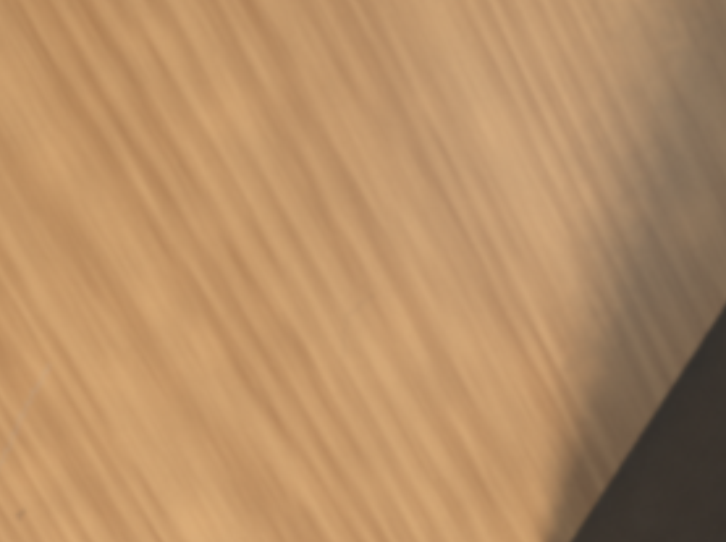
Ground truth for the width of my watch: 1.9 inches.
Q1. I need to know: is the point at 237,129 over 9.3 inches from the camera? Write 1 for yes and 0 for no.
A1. 0

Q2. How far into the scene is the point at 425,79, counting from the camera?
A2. 5.9 inches.

